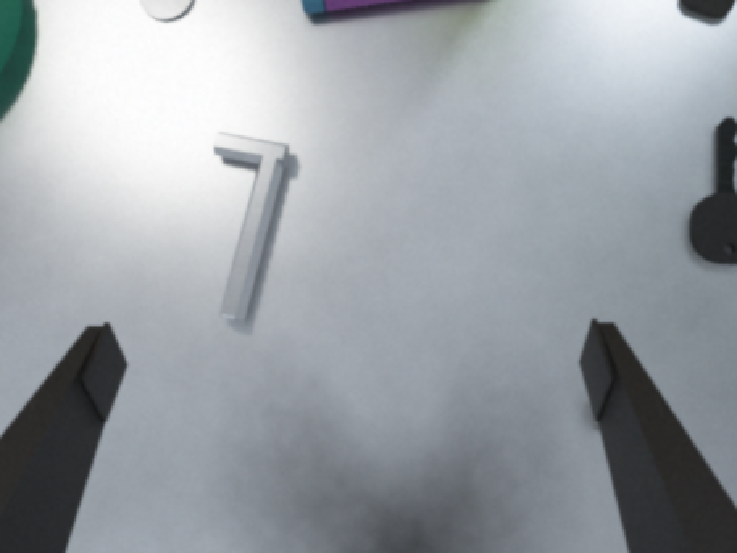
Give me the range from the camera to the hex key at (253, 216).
9.3 inches
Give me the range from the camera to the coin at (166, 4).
10.3 inches
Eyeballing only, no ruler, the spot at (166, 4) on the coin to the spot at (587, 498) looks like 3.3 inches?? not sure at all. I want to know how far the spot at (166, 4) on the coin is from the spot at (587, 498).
9.7 inches
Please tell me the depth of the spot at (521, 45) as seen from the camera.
9.9 inches
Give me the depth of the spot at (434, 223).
9.5 inches
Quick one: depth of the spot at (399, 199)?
9.6 inches
